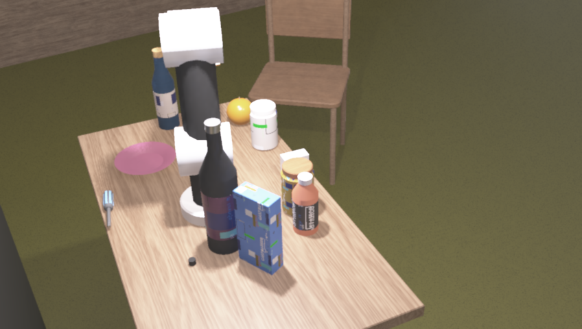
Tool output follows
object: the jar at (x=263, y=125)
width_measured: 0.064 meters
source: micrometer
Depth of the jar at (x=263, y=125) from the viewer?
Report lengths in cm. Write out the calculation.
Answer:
Actual size ≈ 6.4 cm (your figure)
Opposite edges: (250, 125), (277, 124)
Size in the image = sqrt((277 - 250)^2 + (125 - 124)^2) = 27 px
Focal length ≈ 600 px
Distance = focal length * actual size / size in the image = 600 * 6.4 / 27 = 142.2 cm
